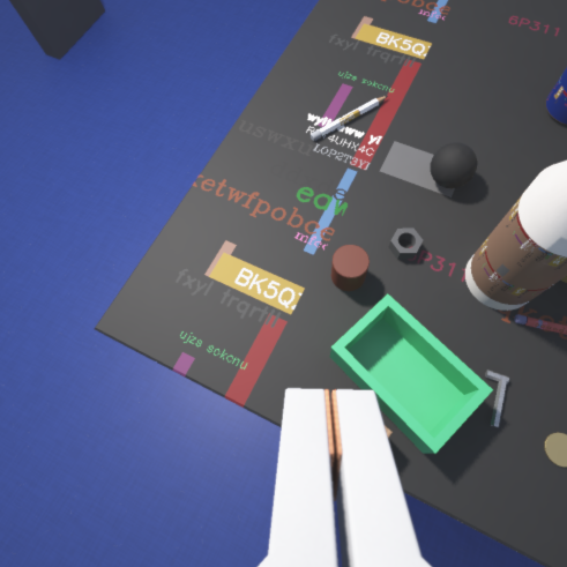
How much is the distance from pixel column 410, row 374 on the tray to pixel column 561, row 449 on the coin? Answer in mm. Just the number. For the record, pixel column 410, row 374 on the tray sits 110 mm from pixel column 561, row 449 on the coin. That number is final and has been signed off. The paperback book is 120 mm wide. 110
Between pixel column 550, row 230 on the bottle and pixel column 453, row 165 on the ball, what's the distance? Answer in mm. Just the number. 129
